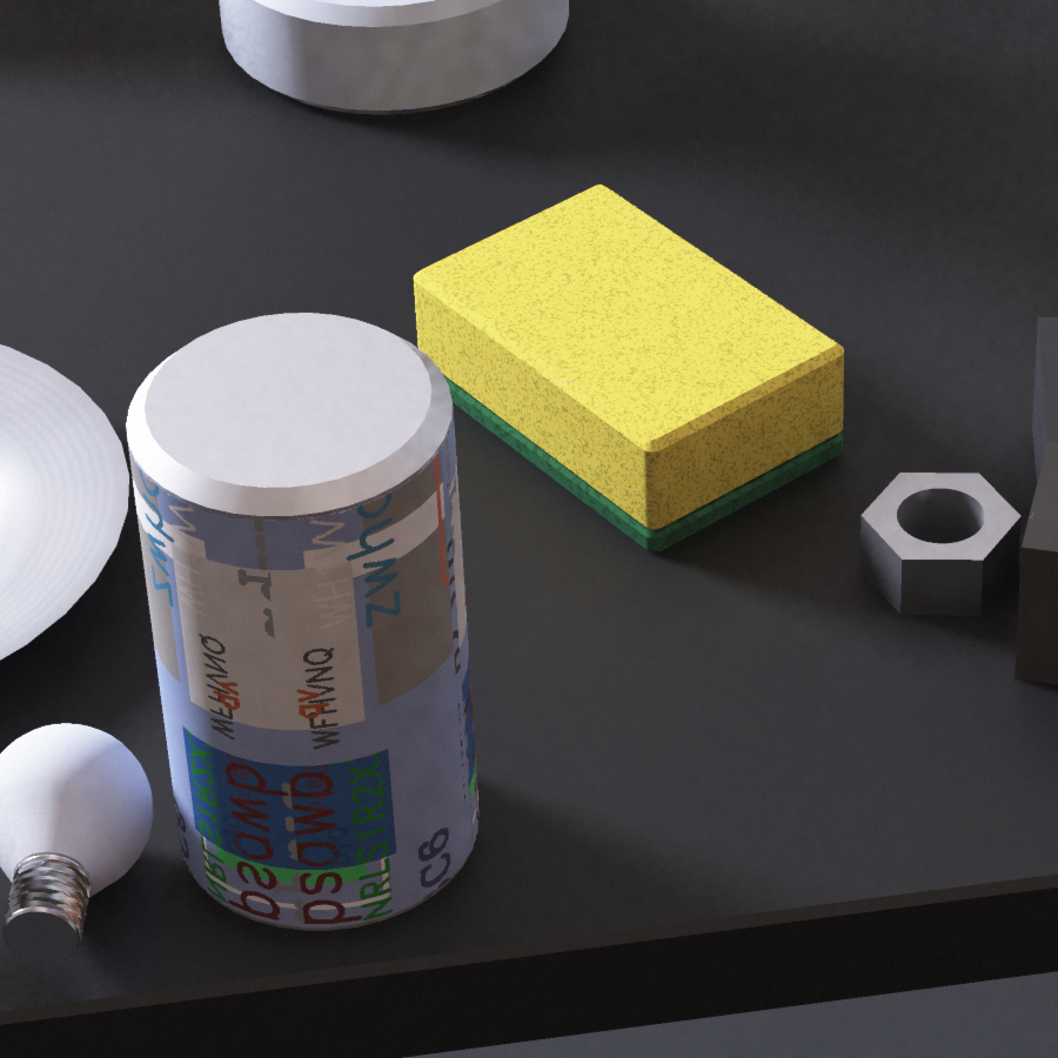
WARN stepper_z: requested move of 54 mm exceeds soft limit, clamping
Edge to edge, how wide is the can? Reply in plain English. For the can, the width is 65 mm.
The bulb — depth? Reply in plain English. The camera sees the bulb at a depth of 840 mm.
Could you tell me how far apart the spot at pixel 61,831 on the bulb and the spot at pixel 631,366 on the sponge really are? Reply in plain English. Measured point to point, the spot at pixel 61,831 on the bulb and the spot at pixel 631,366 on the sponge are 196 mm apart.
